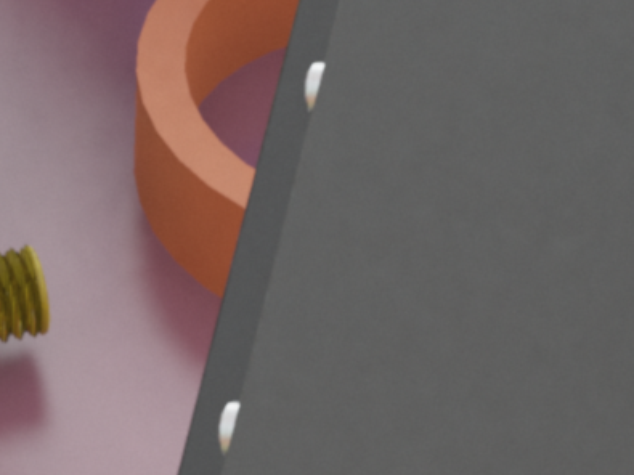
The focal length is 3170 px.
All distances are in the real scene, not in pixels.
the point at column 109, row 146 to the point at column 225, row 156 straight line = 4 centimeters
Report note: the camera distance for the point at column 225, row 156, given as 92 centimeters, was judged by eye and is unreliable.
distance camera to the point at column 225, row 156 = 54 centimeters
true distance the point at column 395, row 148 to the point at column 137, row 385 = 27 centimeters
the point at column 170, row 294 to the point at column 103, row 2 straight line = 8 centimeters
